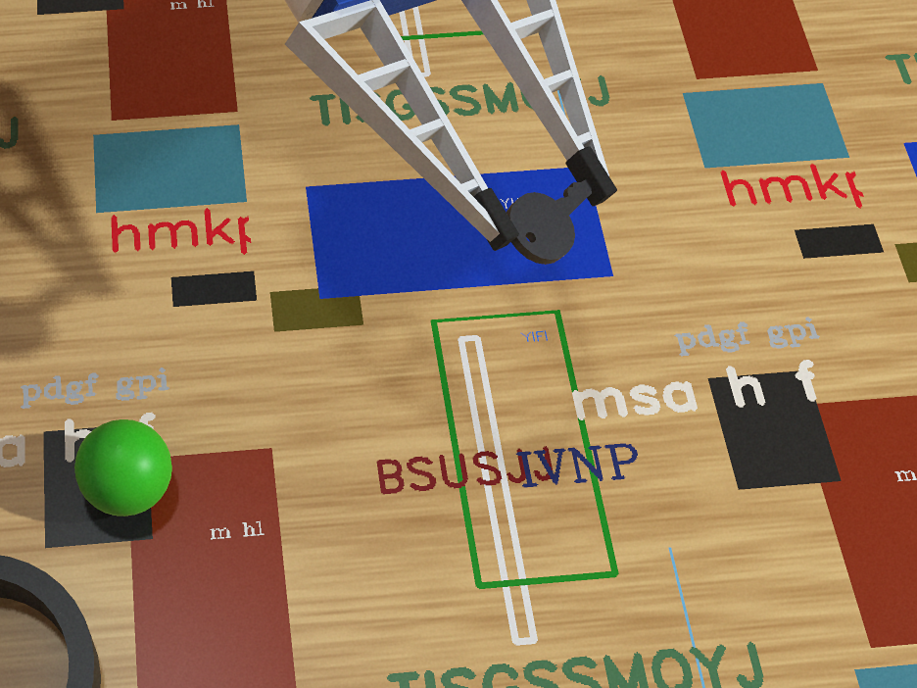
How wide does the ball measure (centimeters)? 3.8
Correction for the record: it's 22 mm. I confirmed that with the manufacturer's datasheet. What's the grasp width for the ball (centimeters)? 2.2
